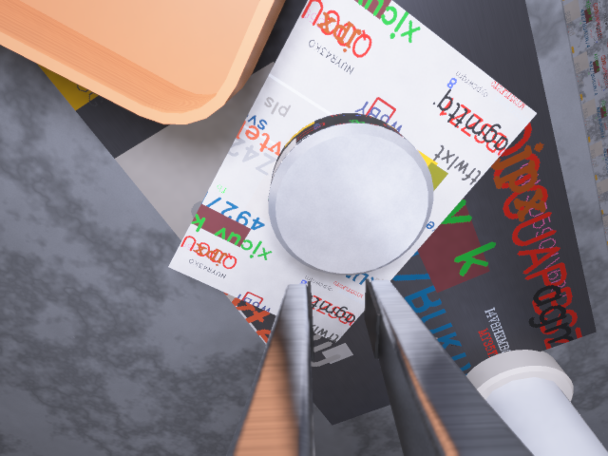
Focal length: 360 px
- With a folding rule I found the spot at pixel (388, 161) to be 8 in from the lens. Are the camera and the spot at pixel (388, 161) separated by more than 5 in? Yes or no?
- Yes.
